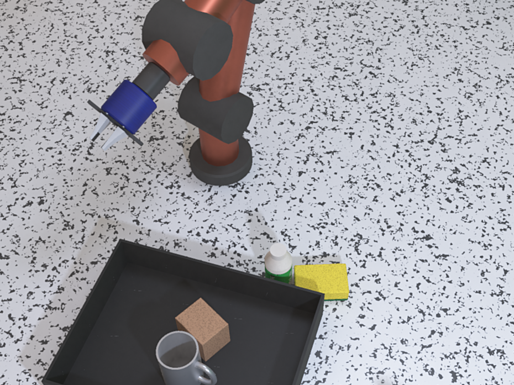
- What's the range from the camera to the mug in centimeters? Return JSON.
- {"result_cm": 127}
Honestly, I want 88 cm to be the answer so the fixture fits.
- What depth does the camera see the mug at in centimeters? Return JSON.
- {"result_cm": 127}
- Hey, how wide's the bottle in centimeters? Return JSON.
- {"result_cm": 5}
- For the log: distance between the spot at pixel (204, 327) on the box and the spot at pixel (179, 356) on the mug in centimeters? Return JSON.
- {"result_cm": 8}
